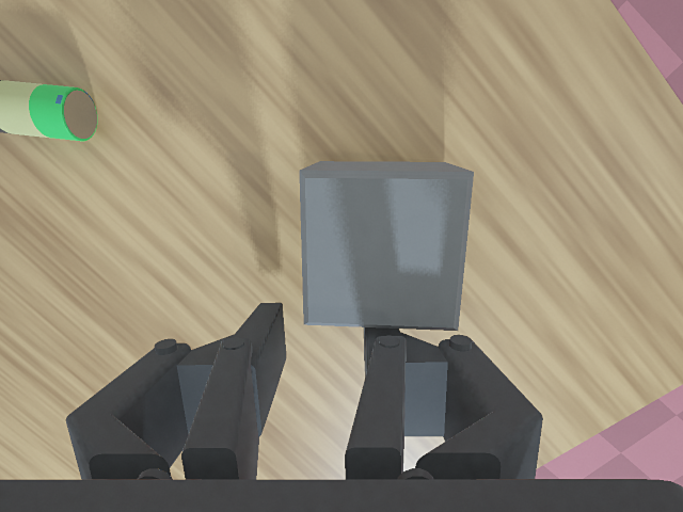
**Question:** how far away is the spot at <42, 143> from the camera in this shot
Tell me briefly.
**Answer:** Approximately 12 centimeters.

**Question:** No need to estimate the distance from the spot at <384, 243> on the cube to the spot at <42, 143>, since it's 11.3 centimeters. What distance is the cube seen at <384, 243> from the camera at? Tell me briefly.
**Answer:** 8.4 centimeters from the camera.

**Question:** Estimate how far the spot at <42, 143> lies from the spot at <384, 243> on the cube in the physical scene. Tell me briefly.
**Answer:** It comes to 11.3 centimeters.

